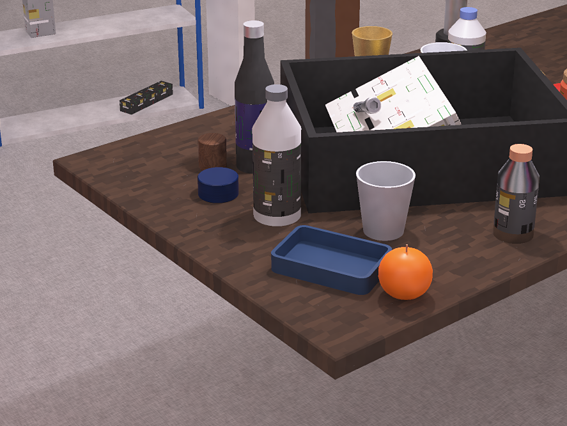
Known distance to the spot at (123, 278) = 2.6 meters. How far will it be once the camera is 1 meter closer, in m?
1.6

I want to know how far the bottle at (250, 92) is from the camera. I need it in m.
1.6

